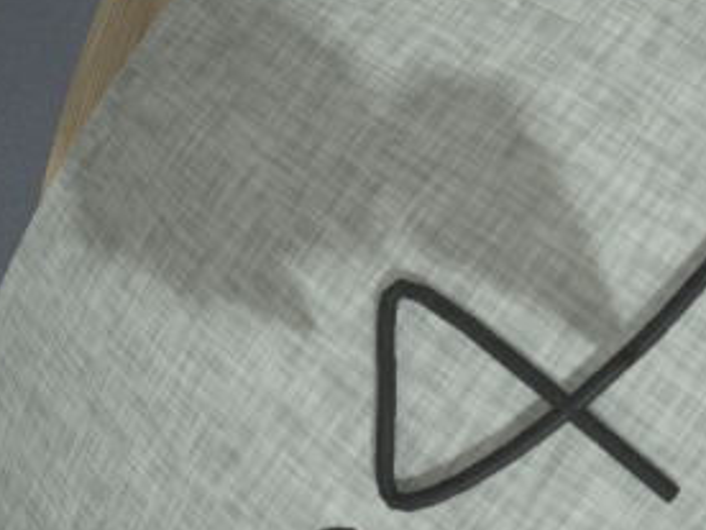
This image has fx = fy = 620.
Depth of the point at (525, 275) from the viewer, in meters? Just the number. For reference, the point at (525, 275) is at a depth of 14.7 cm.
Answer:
0.147
